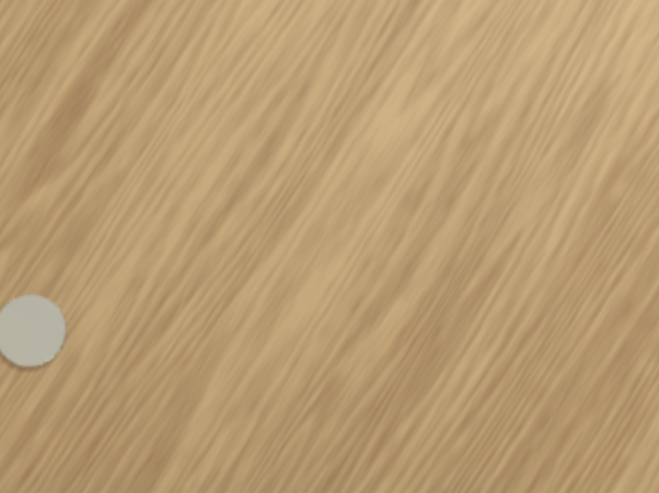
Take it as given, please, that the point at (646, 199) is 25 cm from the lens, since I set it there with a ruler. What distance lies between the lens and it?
25 cm
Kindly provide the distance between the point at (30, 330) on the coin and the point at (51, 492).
5 cm
